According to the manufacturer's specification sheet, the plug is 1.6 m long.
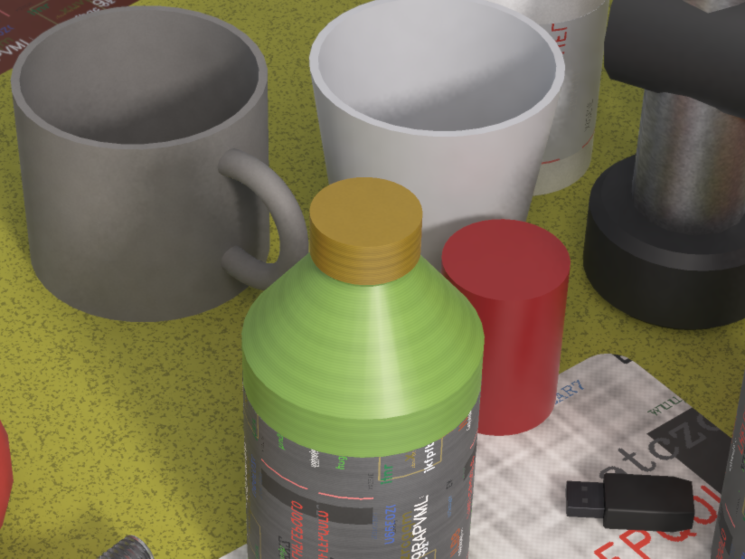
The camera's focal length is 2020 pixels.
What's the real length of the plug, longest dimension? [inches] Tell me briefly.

I think there's been a mix-up: it looks like 1.6 inches, not 1.6 m.

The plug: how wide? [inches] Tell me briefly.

Around 0.7 inches across.

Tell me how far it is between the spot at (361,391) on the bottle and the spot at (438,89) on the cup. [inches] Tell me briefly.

roughly 8.7 inches

